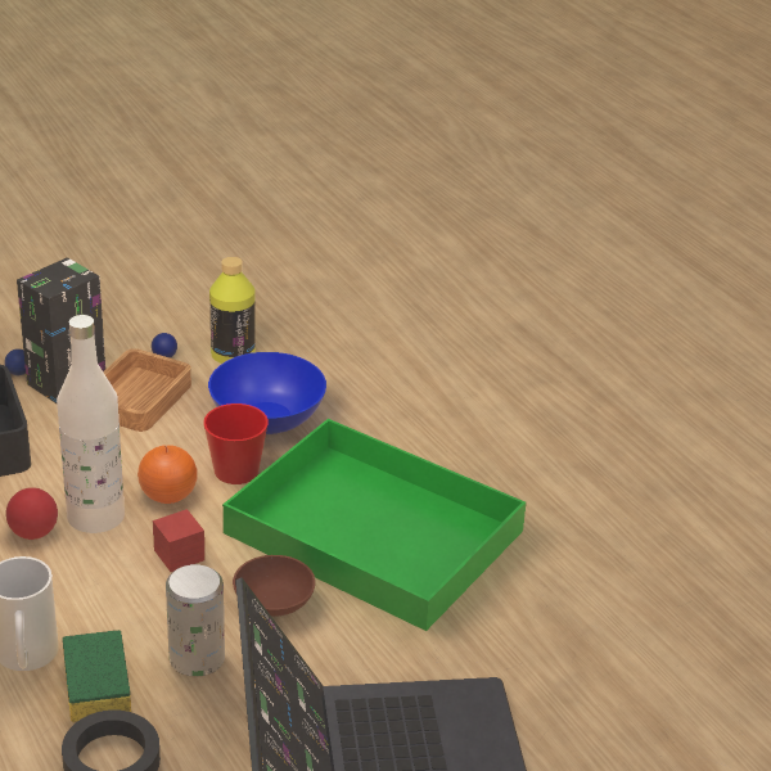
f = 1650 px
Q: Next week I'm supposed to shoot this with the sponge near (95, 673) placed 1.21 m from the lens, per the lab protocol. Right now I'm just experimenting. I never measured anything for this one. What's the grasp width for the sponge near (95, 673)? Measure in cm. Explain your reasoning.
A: Depth ≈ 187.7 cm
Edges: (67, 679), (127, 672)
Apparent size = √((127 - 67)² + (679 - 672)²) = 60 px
Real size = depth · apparent size / focal length = 187.7 · 60 / 1650 = 6.8 cm
